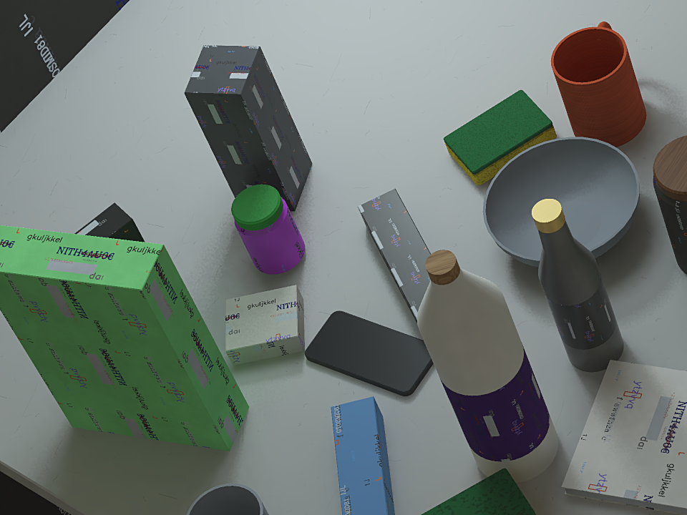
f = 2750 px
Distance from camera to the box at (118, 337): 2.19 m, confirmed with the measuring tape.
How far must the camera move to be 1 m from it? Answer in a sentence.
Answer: That comes to 1.19 m.
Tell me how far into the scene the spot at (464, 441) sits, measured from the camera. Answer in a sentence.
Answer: It's 2.22 m away.
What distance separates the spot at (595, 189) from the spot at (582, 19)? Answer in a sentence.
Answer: I get 0.21 m.
